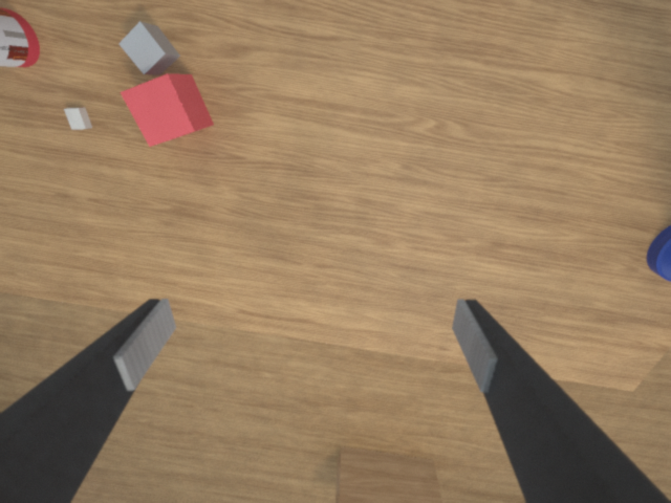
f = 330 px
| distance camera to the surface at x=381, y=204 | 0.44 m |
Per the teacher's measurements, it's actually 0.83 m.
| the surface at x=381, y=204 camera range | 0.83 m |
